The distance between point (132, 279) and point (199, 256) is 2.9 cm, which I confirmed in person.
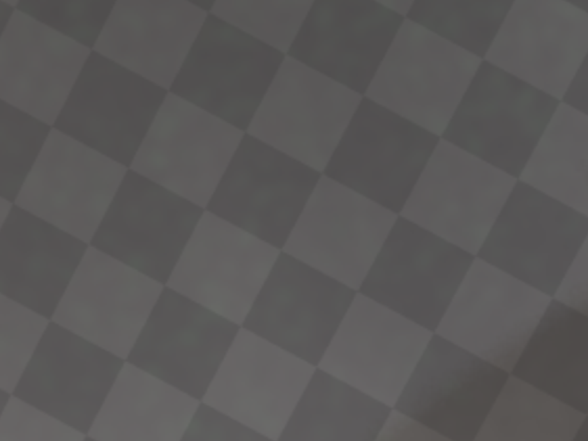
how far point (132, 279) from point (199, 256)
2.9 cm

